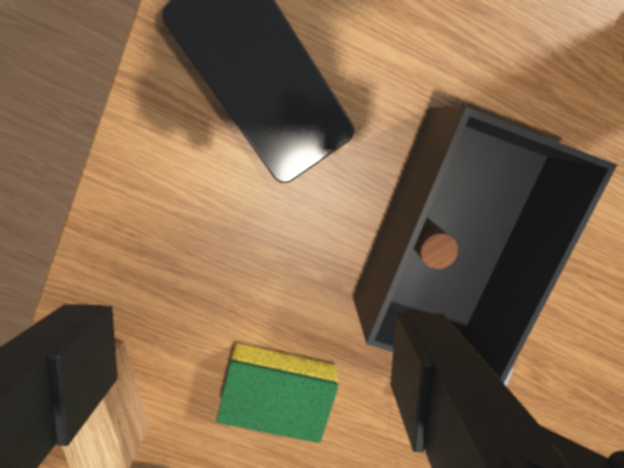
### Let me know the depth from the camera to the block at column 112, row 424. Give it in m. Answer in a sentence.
Along the camera's viewing axis, the block at column 112, row 424 is 0.324 meters out.

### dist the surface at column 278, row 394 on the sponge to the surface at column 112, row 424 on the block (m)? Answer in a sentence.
The 3D distance between the surface at column 278, row 394 on the sponge and the surface at column 112, row 424 on the block comes to 0.121 meters.

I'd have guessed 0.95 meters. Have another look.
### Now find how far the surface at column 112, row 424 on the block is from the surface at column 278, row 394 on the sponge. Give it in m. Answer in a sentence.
The straight-line distance between the surface at column 278, row 394 on the sponge and the surface at column 112, row 424 on the block is 0.121 meters.

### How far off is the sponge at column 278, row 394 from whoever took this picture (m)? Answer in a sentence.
The distance from the camera to the sponge at column 278, row 394 is 0.344 meters.

